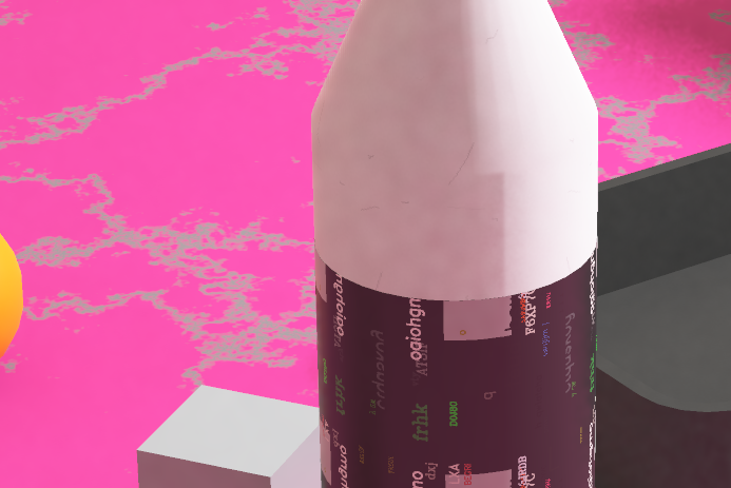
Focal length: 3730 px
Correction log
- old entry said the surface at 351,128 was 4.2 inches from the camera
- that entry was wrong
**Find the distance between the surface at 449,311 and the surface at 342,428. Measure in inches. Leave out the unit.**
2.2

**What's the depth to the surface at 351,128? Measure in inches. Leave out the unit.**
38

